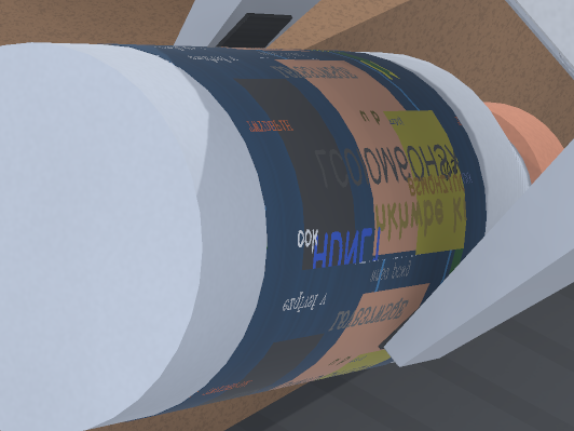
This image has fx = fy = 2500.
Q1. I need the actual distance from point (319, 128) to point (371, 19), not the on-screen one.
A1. About 106 mm.

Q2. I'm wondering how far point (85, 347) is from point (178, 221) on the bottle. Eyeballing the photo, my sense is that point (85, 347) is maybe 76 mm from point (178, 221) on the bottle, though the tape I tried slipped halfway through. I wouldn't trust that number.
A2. About 19 mm.

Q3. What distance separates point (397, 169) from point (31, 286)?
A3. About 58 mm.

